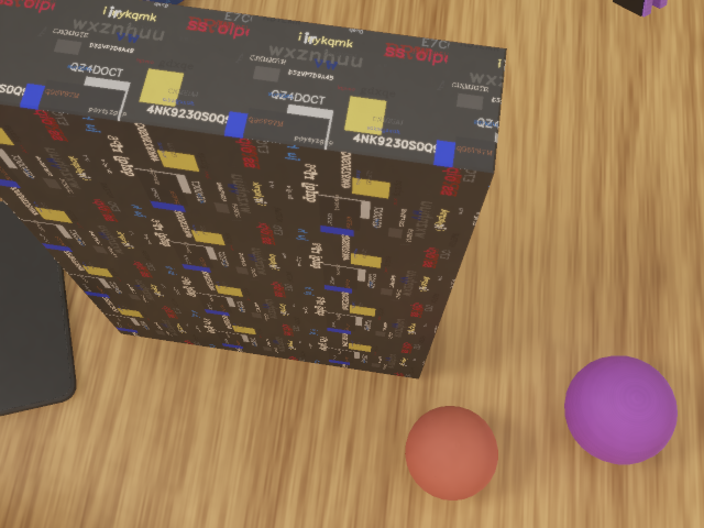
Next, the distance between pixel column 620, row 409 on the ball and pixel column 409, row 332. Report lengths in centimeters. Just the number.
13.5
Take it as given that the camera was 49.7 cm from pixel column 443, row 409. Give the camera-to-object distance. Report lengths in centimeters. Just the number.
49.7
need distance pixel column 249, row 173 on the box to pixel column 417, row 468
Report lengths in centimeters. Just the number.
25.3
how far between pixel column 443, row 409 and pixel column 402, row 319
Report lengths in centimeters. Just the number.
9.1
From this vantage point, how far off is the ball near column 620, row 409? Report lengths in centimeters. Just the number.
47.7
